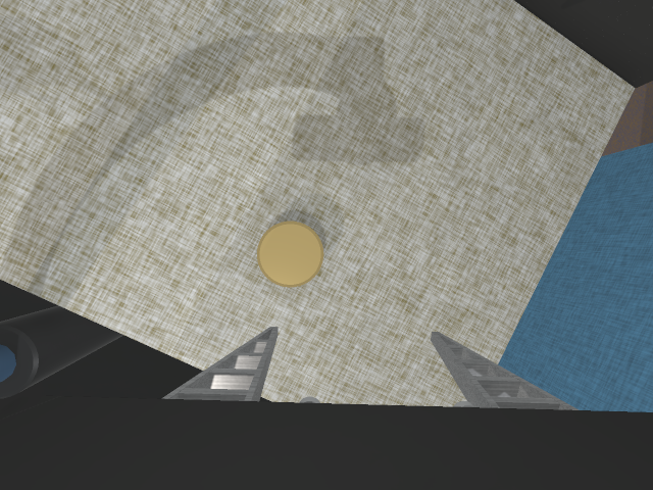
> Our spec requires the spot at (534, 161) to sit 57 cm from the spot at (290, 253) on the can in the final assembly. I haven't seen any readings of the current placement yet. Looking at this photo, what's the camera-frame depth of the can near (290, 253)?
Depth: 32.2 cm.
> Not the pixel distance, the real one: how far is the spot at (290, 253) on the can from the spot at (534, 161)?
My estimate is 40.2 cm.
